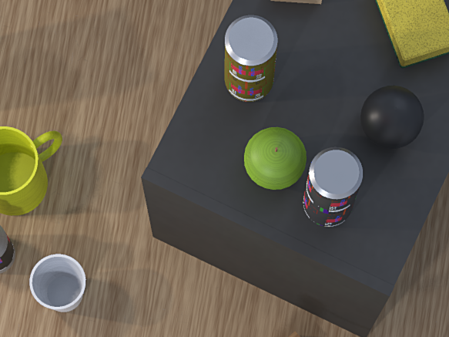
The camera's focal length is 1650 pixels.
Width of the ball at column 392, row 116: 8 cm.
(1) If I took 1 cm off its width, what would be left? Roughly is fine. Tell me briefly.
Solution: That would be 7 cm.
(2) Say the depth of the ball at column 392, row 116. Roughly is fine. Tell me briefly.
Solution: That's 209 cm.
